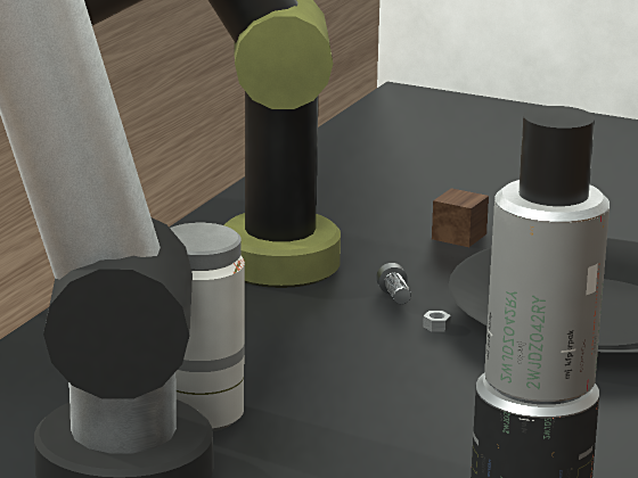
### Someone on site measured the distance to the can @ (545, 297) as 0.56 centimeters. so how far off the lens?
About 116.1 centimeters, going by the photo. Is 0.56 centimeters a typo?

